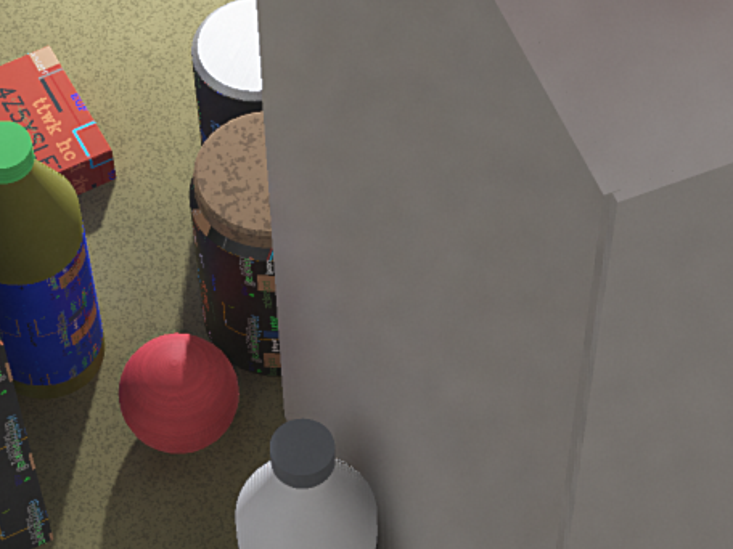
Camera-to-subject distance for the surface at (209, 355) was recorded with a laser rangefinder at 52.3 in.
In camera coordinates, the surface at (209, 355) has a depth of 52.3 in.
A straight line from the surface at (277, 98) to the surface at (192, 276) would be 13.7 in long.
